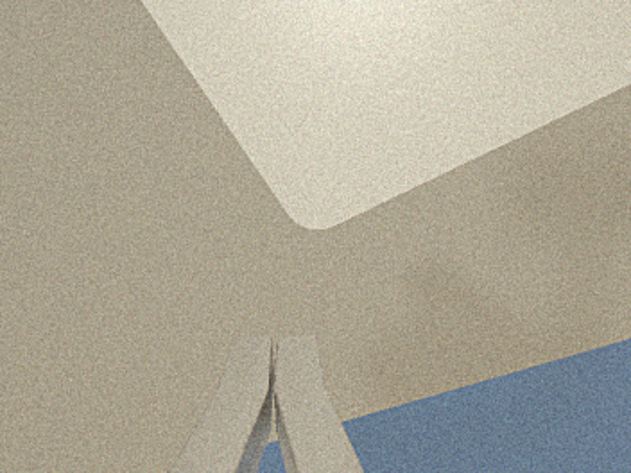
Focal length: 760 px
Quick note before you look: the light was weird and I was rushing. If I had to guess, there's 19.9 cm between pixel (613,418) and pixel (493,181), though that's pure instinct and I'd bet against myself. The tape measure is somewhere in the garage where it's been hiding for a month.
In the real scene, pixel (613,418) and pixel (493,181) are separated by 127.3 cm, point to point.
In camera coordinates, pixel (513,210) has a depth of 38.1 cm.
